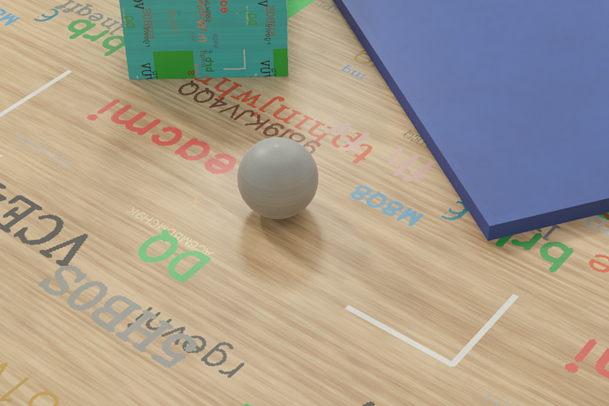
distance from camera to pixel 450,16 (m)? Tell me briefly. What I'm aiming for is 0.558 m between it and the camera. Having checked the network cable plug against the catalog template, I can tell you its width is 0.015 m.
Approximately 0.8 m.
